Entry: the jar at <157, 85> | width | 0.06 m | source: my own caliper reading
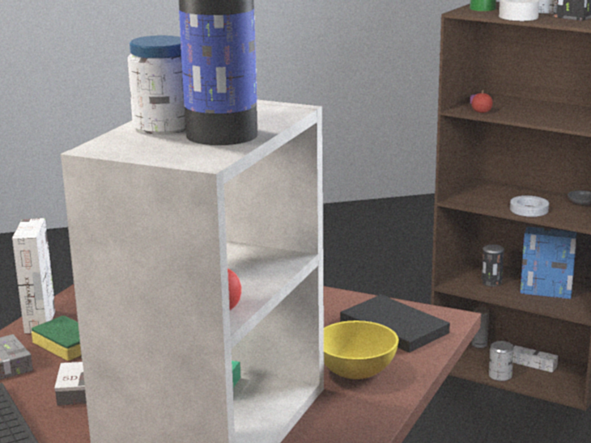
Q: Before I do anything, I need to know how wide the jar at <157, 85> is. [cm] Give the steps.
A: True size = 6.0 cm (as stated)
Answer: 6.0 cm
